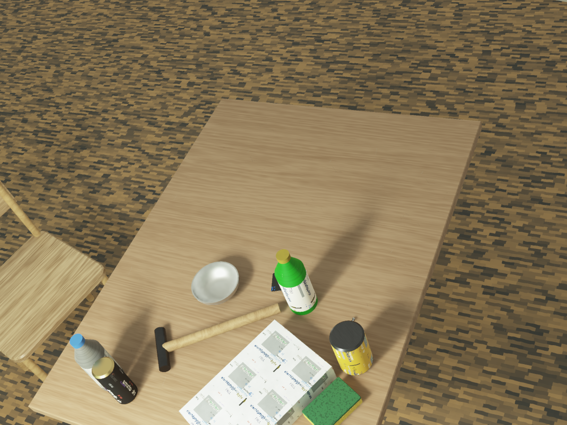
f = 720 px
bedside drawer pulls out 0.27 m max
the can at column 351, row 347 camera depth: 1.46 m
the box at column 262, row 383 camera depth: 1.52 m
